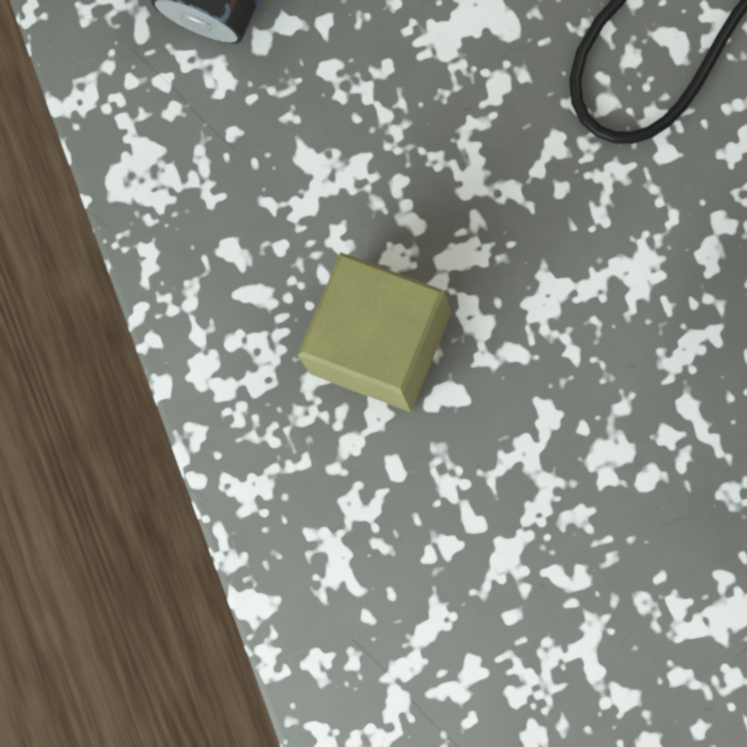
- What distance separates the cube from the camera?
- The cube is at a depth of 29.8 inches.
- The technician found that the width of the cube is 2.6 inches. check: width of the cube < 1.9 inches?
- No.
